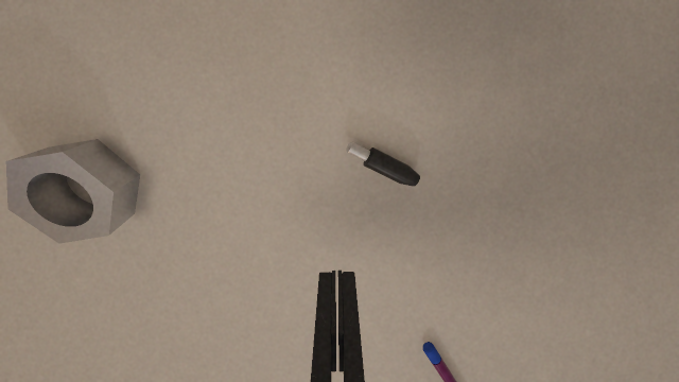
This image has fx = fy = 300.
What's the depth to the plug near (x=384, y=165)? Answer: 0.137 meters
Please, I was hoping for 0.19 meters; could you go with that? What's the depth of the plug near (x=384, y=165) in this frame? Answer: 0.137 meters
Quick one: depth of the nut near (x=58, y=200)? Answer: 0.135 meters
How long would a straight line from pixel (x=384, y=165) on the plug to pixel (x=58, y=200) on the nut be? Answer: 0.148 meters
